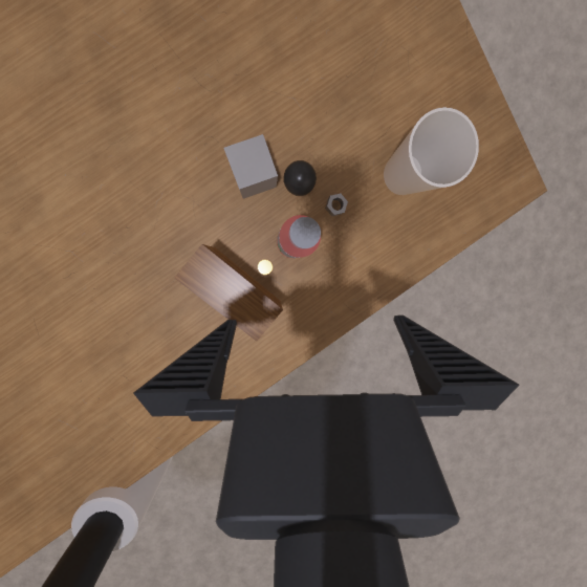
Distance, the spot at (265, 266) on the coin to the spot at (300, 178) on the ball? 12.3 cm
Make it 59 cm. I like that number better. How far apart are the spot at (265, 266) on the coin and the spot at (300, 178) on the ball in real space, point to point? 12.3 cm
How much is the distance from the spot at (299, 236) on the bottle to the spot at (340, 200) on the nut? 14.7 cm
